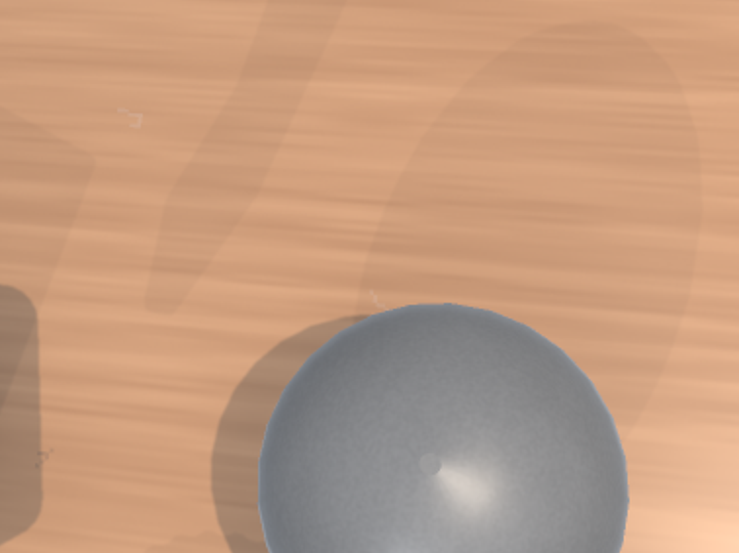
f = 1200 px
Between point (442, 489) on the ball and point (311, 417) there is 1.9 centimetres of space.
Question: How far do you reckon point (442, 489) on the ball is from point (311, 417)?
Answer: 1.9 centimetres

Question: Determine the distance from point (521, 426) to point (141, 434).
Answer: around 7.4 centimetres

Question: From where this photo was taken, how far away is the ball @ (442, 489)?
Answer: around 13.6 centimetres

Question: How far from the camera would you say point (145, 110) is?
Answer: around 20.4 centimetres

